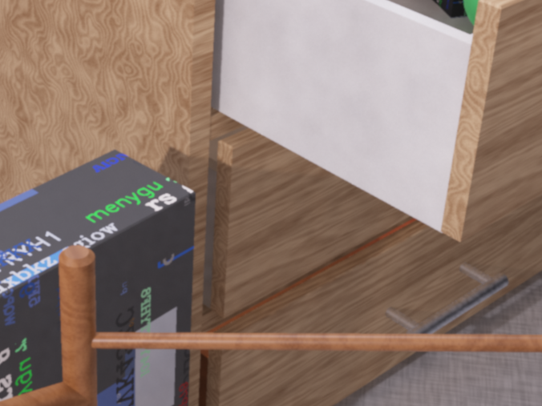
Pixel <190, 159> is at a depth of 697 millimeters.
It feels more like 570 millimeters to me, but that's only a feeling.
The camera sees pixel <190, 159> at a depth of 697 millimeters.
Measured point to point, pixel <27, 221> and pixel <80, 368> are 165 millimeters apart.
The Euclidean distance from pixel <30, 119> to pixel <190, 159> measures 160 millimeters.
